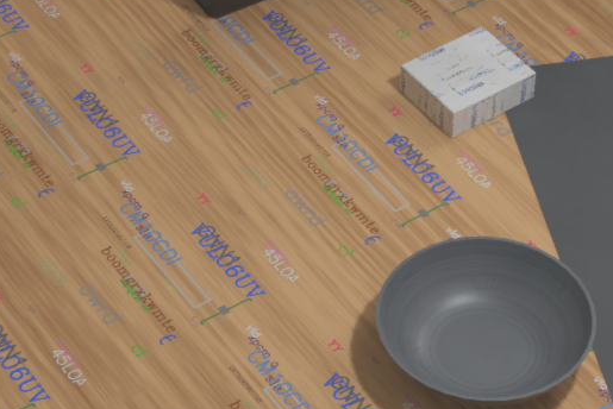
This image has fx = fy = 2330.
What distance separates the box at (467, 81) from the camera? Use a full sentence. The z-distance from the camera to the box at (467, 81) is 6.3 feet.
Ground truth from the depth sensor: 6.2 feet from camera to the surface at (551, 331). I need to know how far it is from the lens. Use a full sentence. The surface at (551, 331) has a depth from the camera of 6.2 feet.
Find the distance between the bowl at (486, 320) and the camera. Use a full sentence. The distance from the camera to the bowl at (486, 320) is 6.3 feet.
